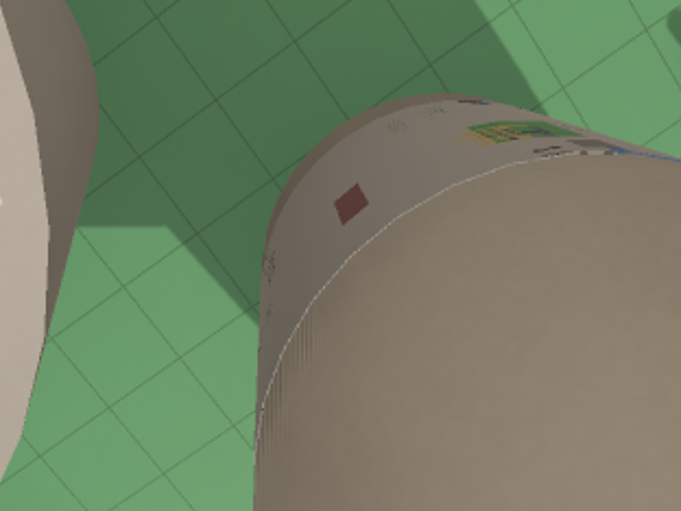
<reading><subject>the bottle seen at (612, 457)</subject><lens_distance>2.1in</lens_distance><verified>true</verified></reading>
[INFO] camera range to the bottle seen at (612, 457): 2.1in.
